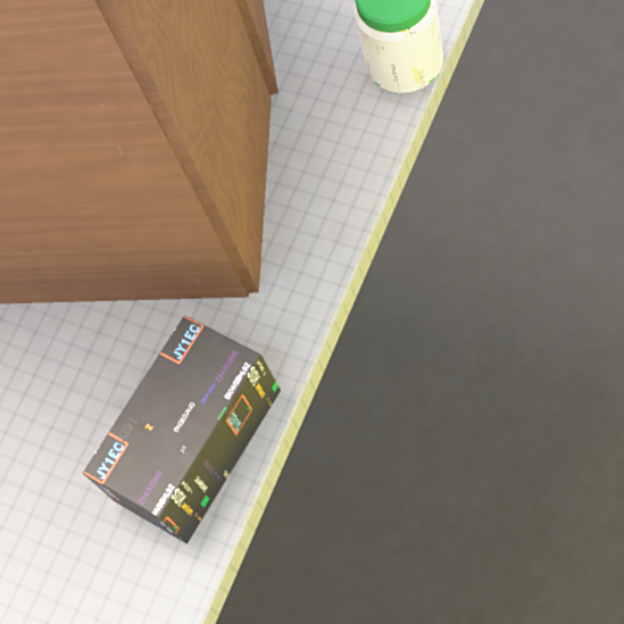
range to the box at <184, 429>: 87.9 centimeters
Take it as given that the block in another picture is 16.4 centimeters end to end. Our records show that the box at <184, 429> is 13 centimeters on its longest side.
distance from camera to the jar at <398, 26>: 95.9 centimeters
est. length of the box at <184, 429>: 13 centimeters
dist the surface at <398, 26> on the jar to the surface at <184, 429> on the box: 32.6 centimeters
